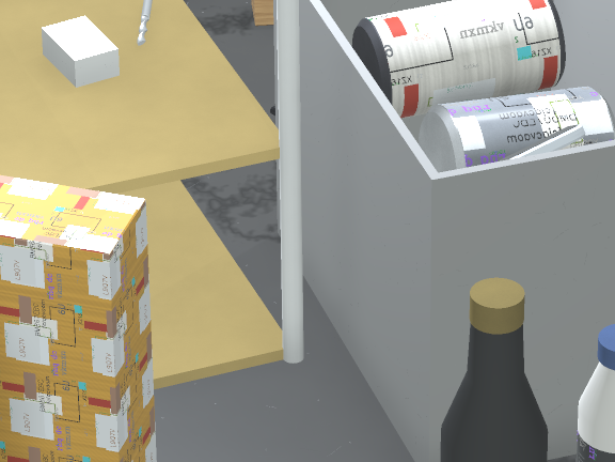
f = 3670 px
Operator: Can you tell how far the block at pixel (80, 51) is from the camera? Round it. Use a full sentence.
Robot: The block at pixel (80, 51) sits 2.3 meters from the camera.
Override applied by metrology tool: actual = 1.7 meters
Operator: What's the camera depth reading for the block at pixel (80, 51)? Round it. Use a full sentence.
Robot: The z-distance from the camera to the block at pixel (80, 51) is 1.7 meters.
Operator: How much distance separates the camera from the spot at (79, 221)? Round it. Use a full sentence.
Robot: Seen from the camera, the spot at (79, 221) lies at a depth of 1.5 meters.
